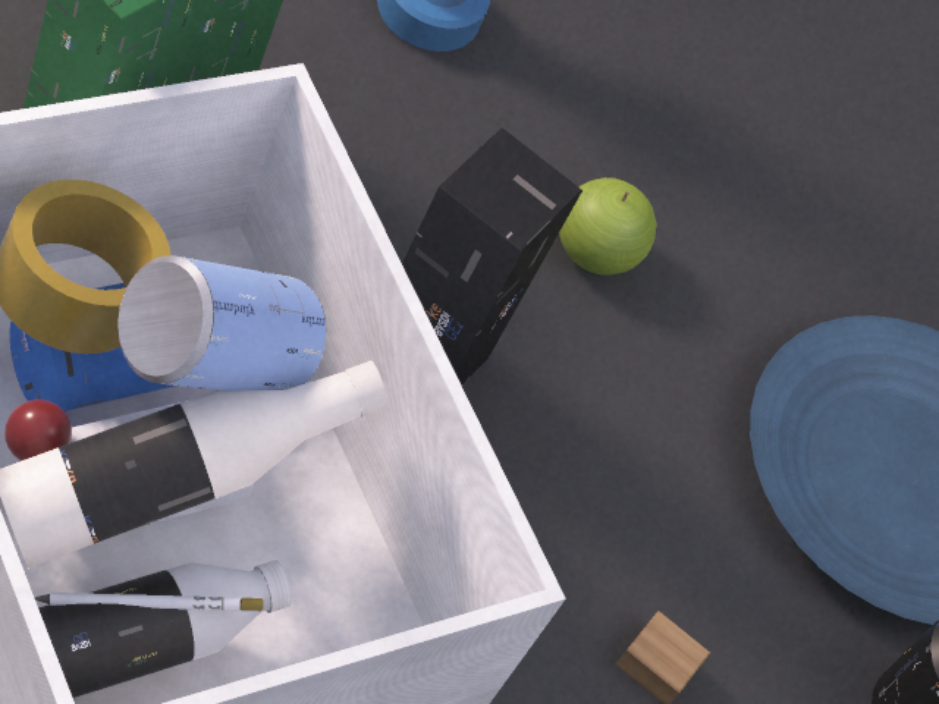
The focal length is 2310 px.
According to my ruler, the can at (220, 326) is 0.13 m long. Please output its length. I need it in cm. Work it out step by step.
Physical size: about 13.0 cm (as stated)
There's nothing to calculate: the length is 13.0 cm.
